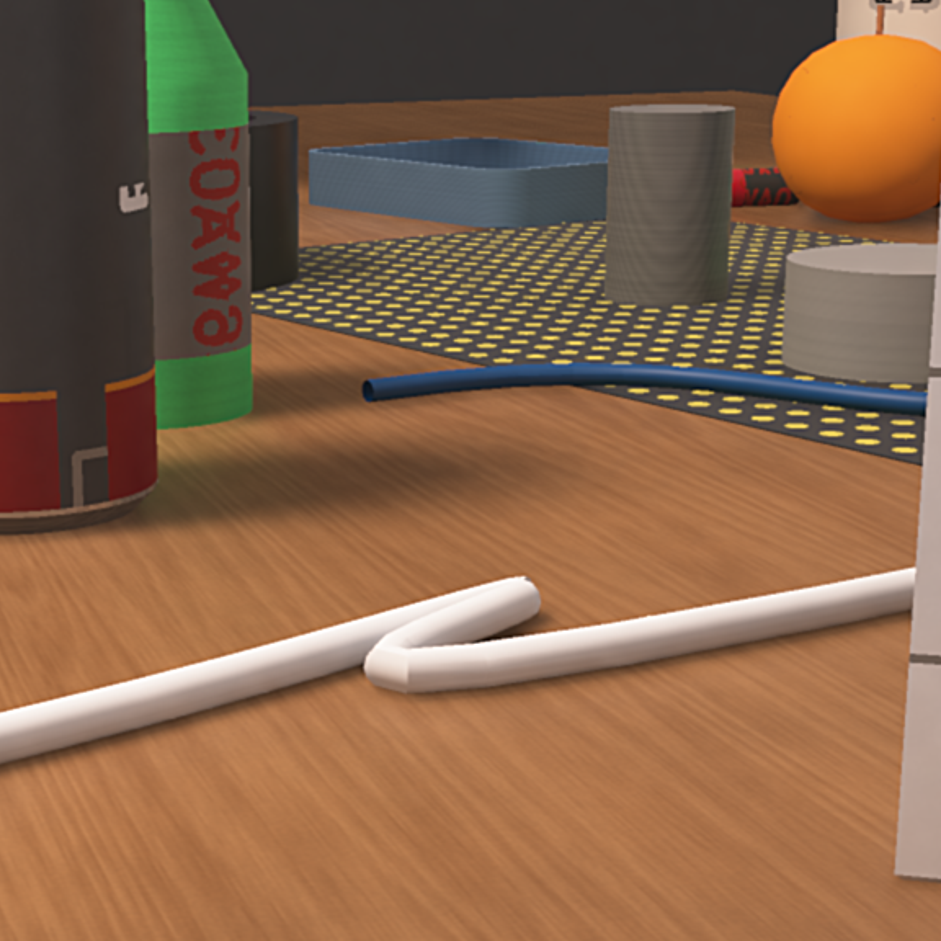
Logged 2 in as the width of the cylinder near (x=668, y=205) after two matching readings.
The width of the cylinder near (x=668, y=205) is 2 in.
